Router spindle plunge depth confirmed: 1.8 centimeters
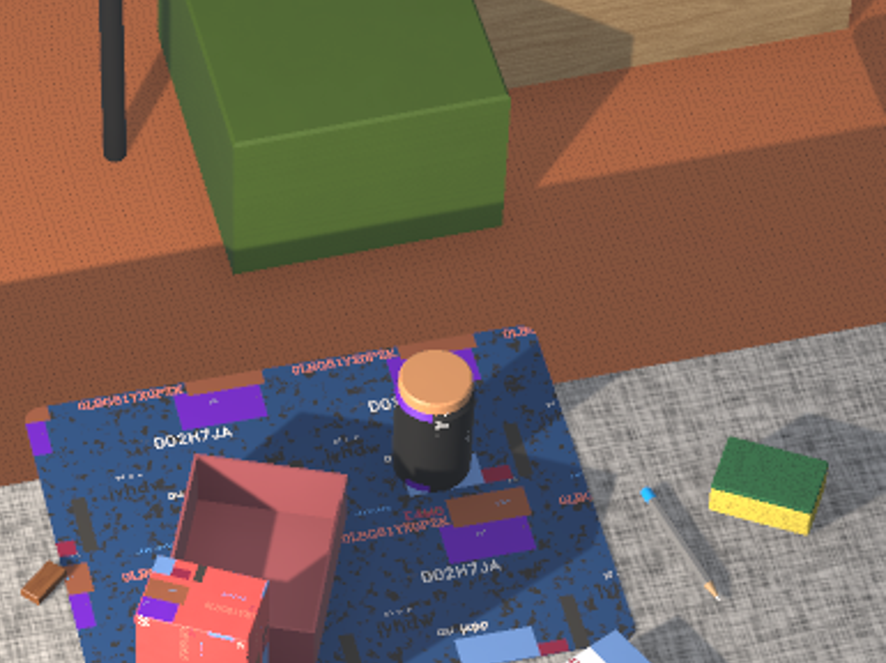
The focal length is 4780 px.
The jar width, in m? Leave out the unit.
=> 0.07
